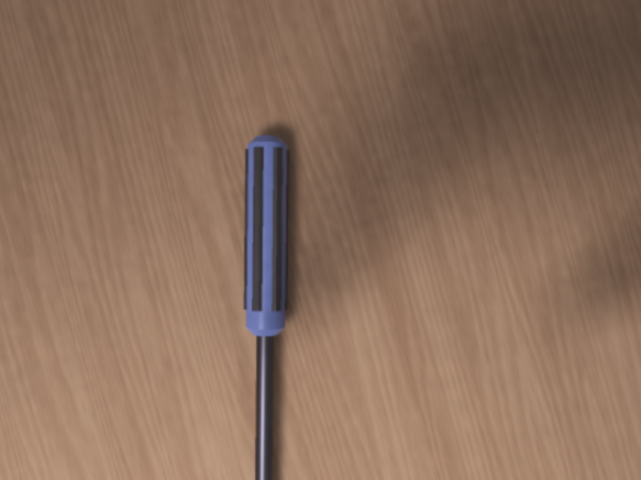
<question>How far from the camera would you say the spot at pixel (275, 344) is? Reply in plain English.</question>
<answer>It's 240 millimeters away.</answer>
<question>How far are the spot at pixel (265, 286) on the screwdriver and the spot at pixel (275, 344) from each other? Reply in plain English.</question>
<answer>That's roughly 30 millimeters.</answer>
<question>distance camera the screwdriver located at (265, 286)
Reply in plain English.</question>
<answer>224 millimeters, roughly.</answer>
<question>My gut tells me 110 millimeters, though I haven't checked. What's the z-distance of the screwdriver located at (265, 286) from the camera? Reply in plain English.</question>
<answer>It's about 224 millimeters away.</answer>
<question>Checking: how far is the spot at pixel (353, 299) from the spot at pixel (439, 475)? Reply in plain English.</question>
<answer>Around 81 millimeters.</answer>
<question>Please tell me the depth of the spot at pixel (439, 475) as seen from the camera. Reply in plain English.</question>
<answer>It's roughly 242 millimeters from the lens.</answer>
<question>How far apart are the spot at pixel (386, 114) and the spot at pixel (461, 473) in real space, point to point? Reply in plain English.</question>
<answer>I'd say 153 millimeters.</answer>
